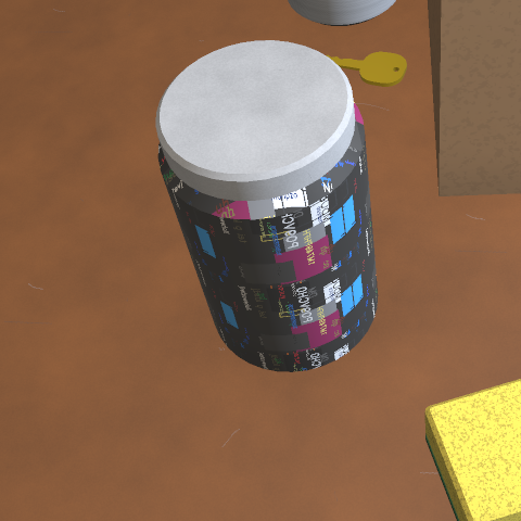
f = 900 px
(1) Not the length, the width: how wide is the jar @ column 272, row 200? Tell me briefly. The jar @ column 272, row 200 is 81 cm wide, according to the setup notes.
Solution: About 81 millimeters, going by the photo. Is 81 cm a typo?
